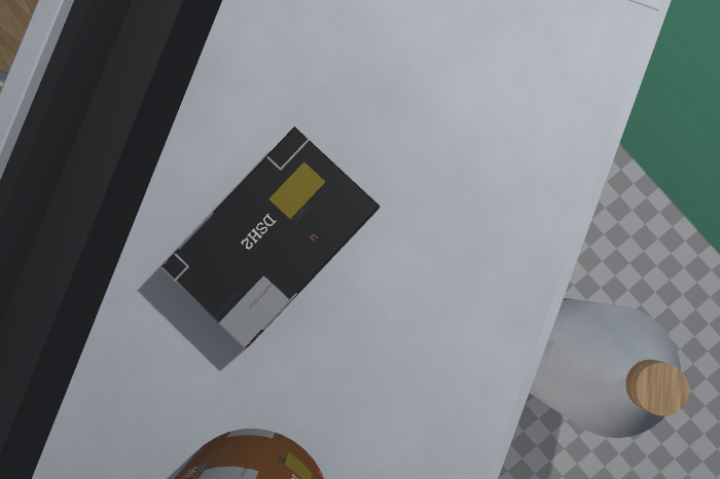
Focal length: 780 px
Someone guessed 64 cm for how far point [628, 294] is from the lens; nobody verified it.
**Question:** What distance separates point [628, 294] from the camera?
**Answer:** about 77 cm

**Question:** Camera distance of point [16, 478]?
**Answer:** about 42 cm

